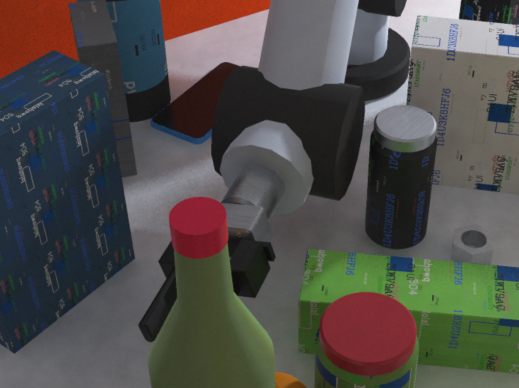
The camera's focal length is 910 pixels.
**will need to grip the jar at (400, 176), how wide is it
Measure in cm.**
5.9 centimetres.

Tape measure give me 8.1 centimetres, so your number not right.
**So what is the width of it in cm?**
8.1 centimetres.

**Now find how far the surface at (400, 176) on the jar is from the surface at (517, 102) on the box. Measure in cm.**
20.8 centimetres.

